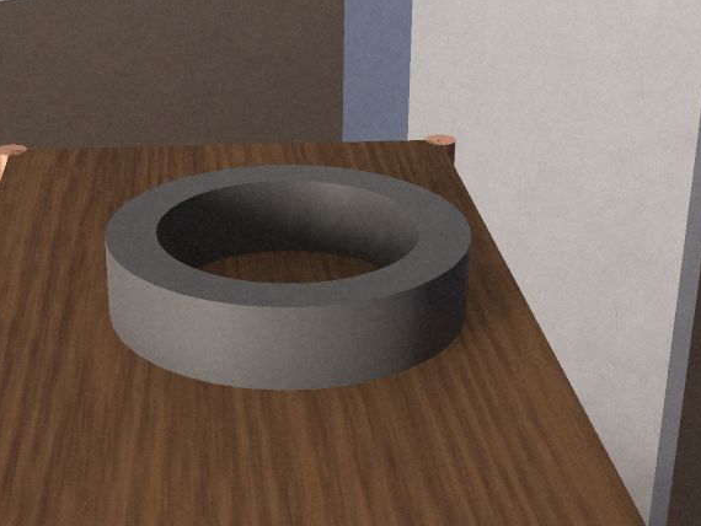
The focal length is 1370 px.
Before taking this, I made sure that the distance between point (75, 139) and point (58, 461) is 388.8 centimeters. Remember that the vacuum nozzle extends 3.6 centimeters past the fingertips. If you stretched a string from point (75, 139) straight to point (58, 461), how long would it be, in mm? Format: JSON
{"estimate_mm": 3888}
